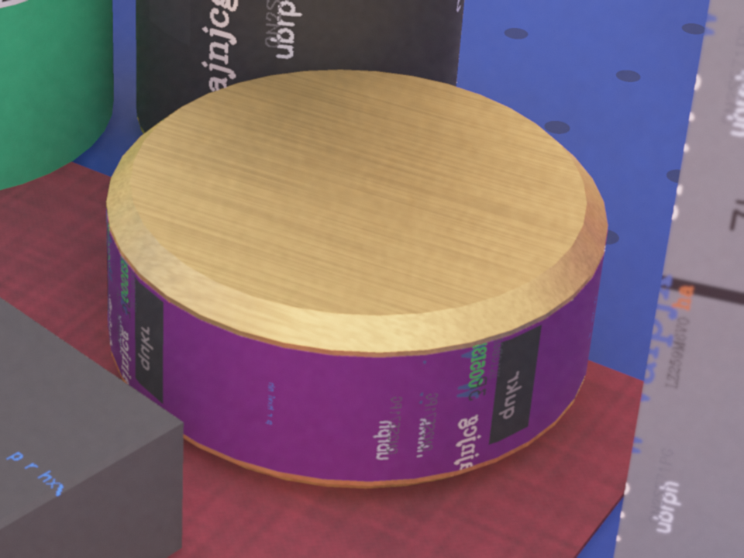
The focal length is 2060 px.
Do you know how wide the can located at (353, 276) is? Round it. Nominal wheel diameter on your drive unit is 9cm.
8cm
